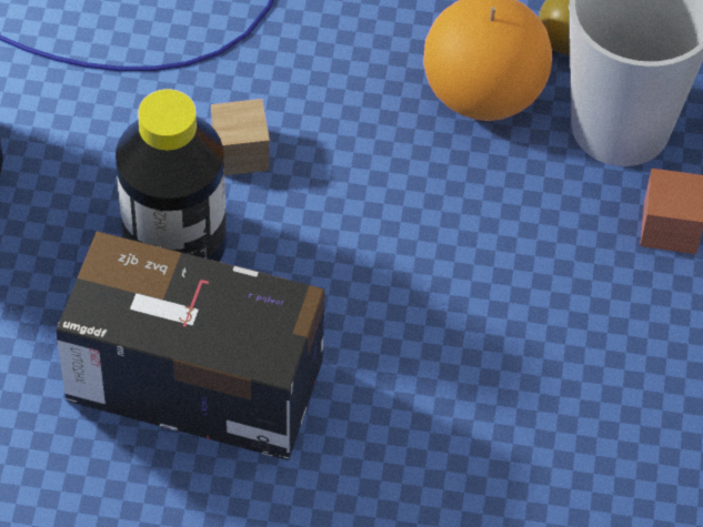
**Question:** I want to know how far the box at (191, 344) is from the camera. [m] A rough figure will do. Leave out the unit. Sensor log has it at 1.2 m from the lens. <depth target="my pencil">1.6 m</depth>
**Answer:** 1.2

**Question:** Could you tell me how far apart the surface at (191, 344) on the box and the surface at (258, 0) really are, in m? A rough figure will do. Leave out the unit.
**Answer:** 0.3

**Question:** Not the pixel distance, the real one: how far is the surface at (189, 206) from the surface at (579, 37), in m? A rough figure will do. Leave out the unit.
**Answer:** 0.2

